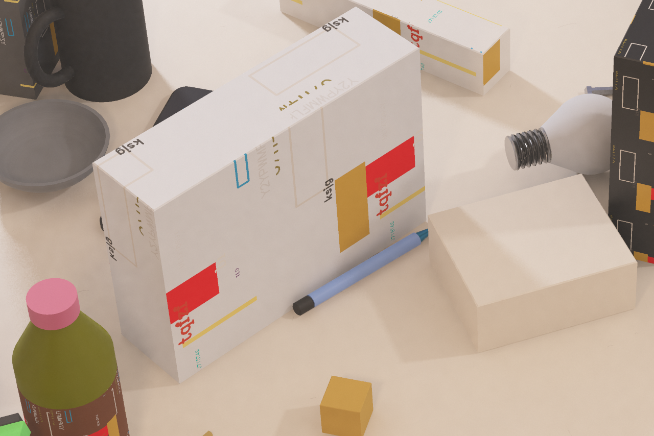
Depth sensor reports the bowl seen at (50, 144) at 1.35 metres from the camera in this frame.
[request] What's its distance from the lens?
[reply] 1.35 metres.
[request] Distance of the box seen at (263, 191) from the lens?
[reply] 1.17 metres.
